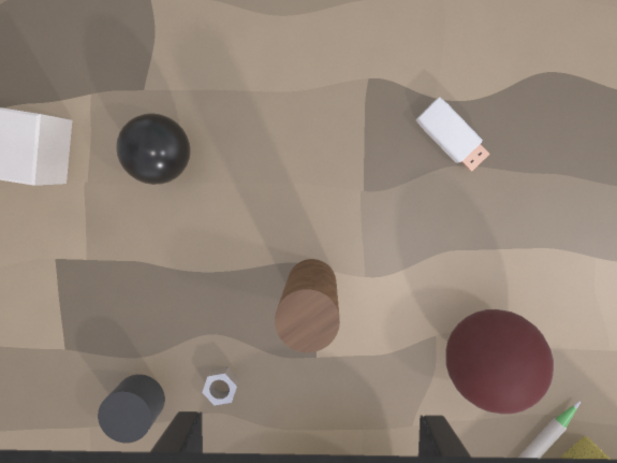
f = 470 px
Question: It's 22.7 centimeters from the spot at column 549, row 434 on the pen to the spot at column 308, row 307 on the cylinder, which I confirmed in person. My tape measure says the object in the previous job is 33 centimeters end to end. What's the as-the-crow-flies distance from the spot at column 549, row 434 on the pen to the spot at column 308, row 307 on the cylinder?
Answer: I get 22.7 centimeters.

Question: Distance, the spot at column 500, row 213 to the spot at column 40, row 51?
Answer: Straight line: 35.1 centimeters.

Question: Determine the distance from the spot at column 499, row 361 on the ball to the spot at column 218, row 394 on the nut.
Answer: Straight line: 20.3 centimeters.

